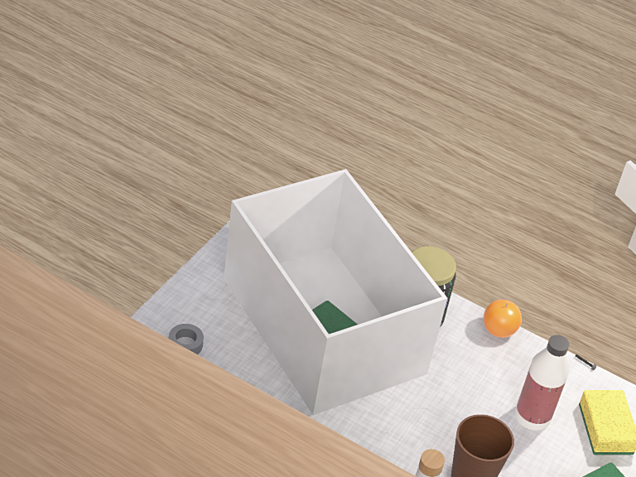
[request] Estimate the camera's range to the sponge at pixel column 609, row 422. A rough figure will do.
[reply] approx. 206 cm
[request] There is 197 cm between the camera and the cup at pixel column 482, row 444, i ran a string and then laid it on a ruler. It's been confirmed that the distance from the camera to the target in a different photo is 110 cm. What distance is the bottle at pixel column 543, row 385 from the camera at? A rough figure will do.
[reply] approx. 201 cm
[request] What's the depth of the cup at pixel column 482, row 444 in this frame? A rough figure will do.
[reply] 197 cm
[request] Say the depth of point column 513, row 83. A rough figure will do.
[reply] approx. 379 cm
